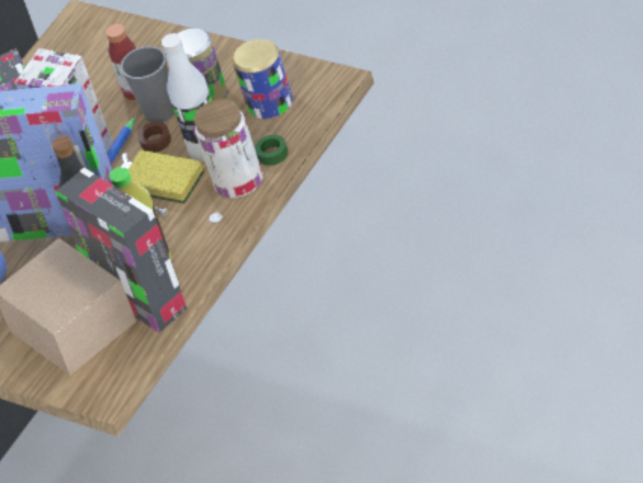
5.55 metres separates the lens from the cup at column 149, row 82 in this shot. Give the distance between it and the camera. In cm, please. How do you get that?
Depth = 555.0 cm (as stated)
No estimate is needed, so the answer is 555.0 cm.
